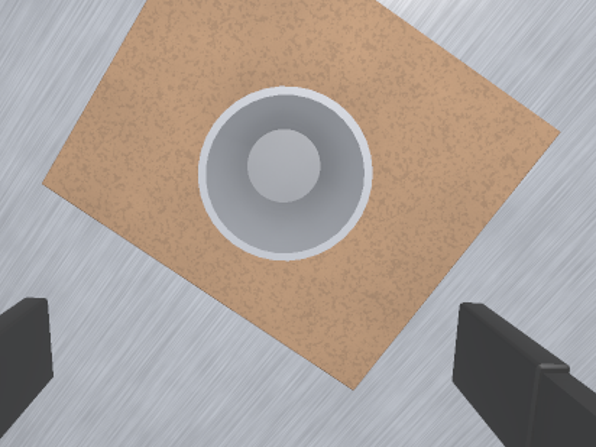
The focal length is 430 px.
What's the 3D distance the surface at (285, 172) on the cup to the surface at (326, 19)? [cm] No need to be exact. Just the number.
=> 8
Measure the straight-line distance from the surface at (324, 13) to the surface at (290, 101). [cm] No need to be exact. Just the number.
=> 9
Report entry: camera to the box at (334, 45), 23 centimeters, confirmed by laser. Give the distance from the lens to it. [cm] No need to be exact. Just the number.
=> 23
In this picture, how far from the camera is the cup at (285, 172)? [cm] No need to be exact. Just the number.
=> 24
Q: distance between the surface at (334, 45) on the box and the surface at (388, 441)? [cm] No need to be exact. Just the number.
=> 33
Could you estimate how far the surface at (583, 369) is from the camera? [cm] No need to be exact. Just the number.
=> 38
